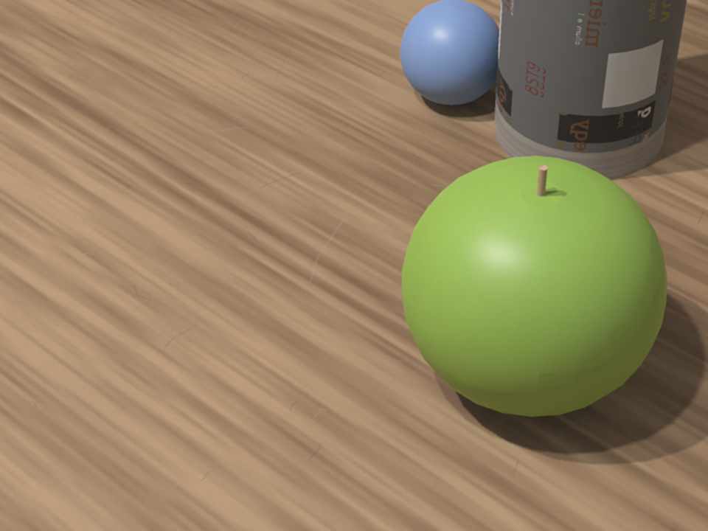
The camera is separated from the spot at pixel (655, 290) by 0.402 m.
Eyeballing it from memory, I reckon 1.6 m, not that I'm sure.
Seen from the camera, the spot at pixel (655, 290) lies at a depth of 0.402 m.
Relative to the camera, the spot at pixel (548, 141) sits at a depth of 0.512 m.
